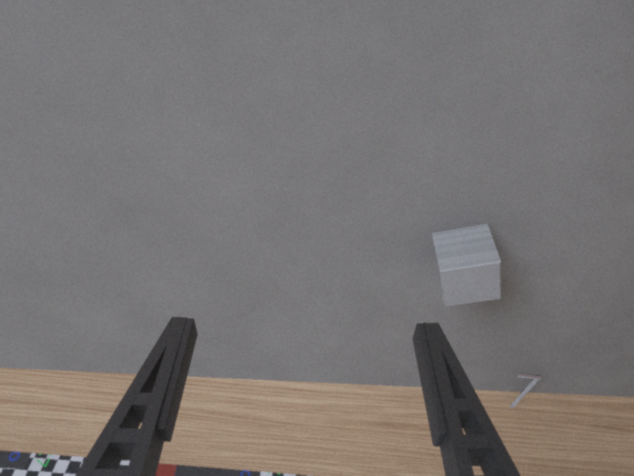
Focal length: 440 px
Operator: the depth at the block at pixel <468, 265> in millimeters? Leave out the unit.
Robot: 222
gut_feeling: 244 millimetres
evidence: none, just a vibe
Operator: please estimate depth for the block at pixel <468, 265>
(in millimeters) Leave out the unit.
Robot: 222
